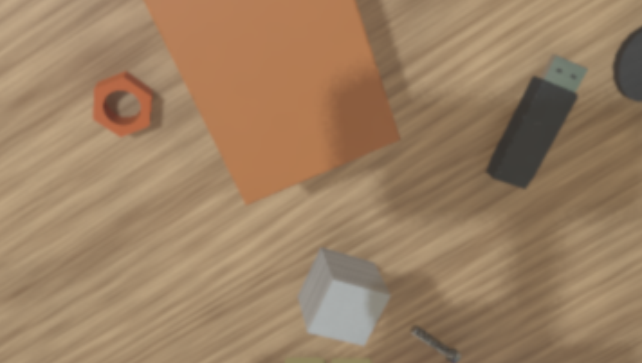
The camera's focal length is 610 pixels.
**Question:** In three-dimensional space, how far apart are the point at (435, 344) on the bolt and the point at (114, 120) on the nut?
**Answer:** 0.15 m

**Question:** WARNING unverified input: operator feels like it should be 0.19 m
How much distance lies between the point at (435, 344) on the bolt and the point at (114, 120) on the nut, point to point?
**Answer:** 0.15 m

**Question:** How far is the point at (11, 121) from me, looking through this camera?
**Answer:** 0.19 m

